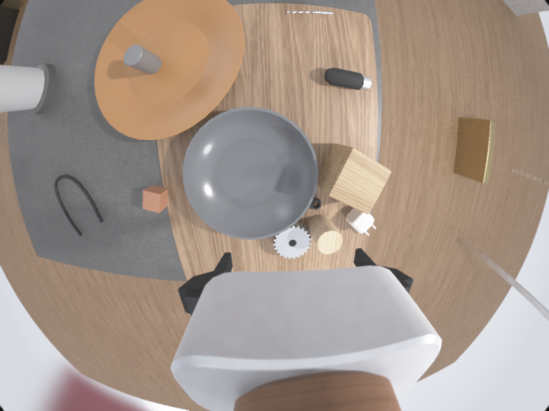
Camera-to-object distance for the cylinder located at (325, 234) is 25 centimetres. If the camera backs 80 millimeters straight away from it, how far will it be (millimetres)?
330 millimeters
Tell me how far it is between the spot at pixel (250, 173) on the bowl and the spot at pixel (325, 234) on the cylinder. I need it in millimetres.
122 millimeters
